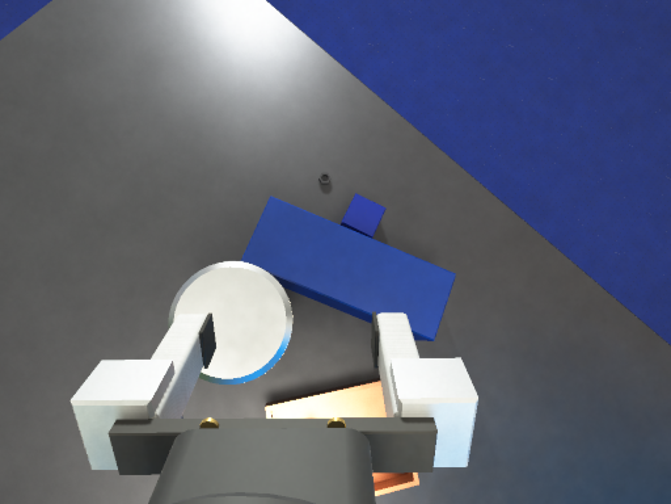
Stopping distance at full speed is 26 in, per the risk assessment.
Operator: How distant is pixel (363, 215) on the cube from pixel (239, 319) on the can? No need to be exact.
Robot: 6 in
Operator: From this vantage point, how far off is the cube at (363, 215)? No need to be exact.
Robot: 14 in
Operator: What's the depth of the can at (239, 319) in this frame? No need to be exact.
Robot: 10 in
